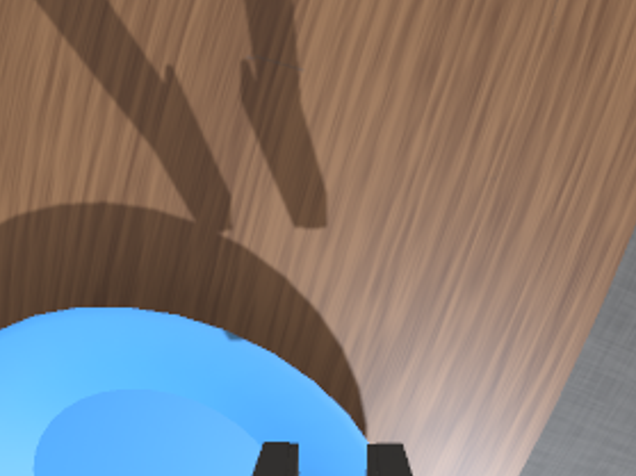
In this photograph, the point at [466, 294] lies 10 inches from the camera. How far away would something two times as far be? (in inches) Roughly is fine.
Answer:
20
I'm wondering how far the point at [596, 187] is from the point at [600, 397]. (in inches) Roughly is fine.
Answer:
4
